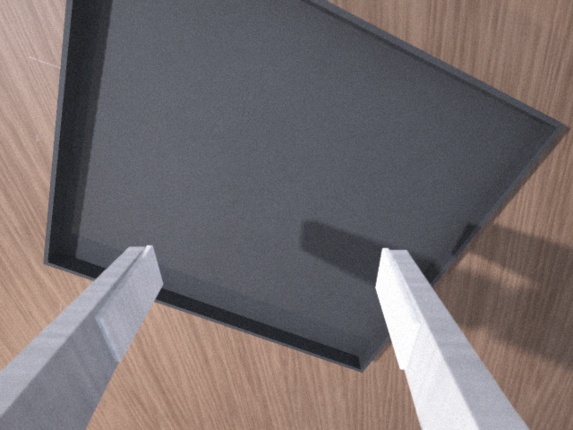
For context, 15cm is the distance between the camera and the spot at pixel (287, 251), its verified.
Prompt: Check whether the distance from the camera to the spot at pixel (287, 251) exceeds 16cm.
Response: no

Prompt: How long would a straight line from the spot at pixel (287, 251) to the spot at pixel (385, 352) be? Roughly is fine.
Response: 9cm

